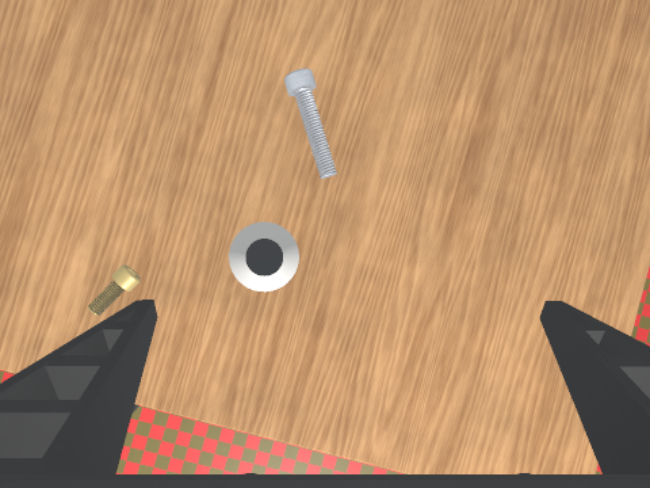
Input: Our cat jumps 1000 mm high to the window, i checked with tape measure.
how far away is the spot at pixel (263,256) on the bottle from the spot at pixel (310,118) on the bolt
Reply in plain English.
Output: Taking depth into account, the spot at pixel (310,118) on the bolt and the spot at pixel (263,256) on the bottle are 190 mm apart.
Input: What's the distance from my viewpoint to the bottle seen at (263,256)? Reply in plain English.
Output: The camera sees the bottle seen at (263,256) at a depth of 393 mm.
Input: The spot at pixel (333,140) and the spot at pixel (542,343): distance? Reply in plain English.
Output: The segment joining the spot at pixel (333,140) and the spot at pixel (542,343) has a length of 329 mm.
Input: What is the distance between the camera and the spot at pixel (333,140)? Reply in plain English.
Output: Seen from the camera, the spot at pixel (333,140) lies at a depth of 544 mm.
